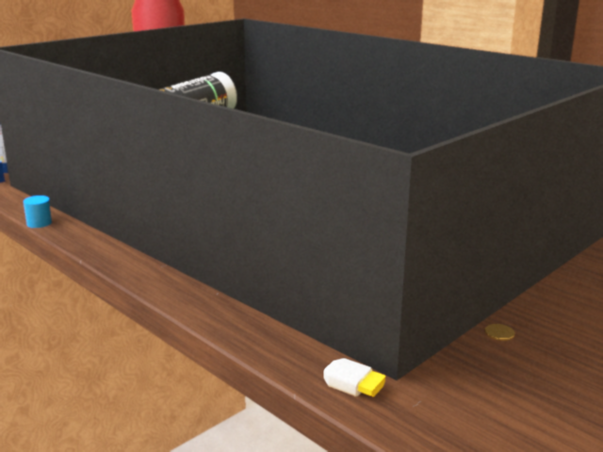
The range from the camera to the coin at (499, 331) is 58.7 cm.
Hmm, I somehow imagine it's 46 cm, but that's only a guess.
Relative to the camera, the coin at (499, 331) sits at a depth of 58.7 cm.
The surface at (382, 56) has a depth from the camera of 94.3 cm.
